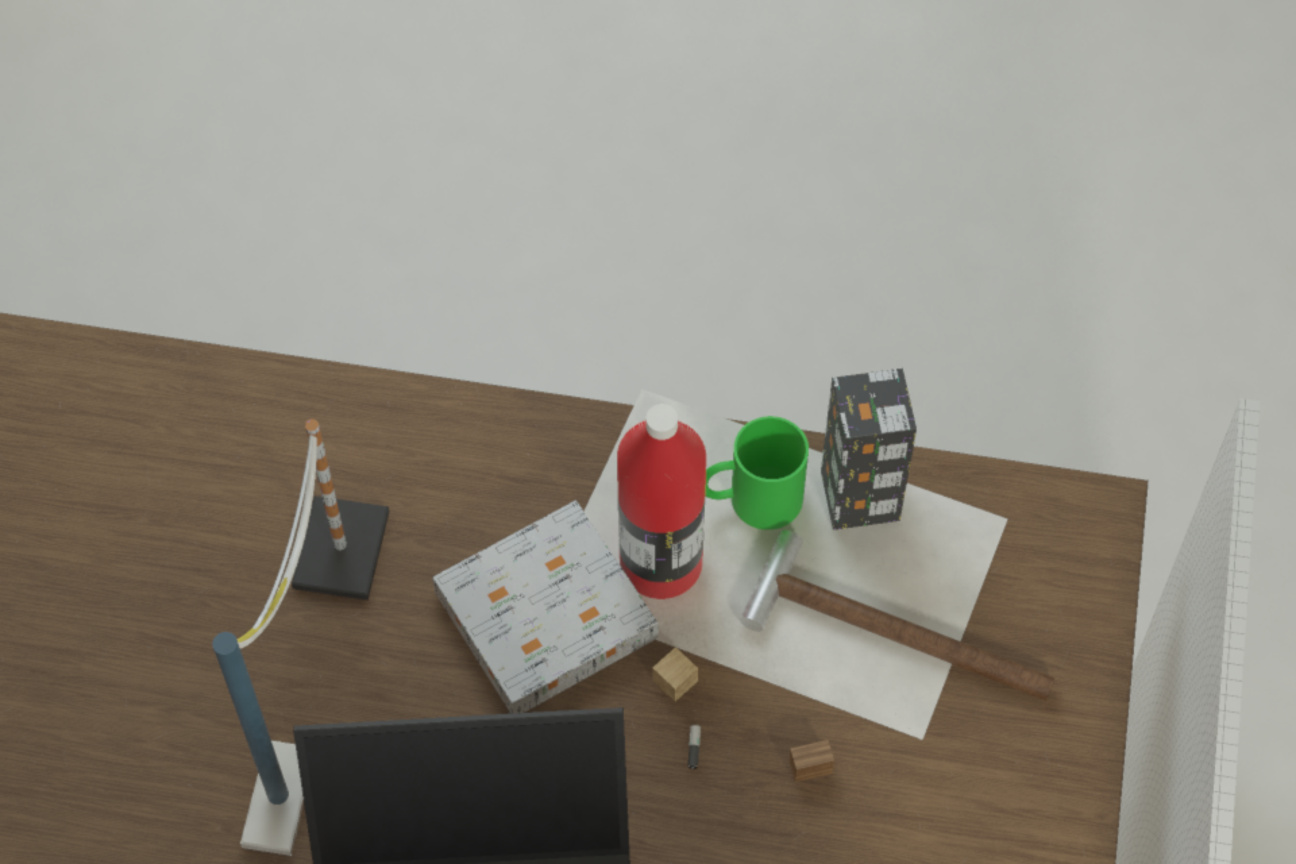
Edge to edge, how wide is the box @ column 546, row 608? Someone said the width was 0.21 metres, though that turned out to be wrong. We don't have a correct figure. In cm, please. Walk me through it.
Distance ≈ 267.2 cm
Edges: (471, 648), (619, 565)
Size in the image = √((619 - 471)² + (648 - 565)²) = 170 px
Focal length ≈ 2600 px
Physical size = distance × size in the image / focal length = 267.2 × 170 / 2600 = 17.5 cm
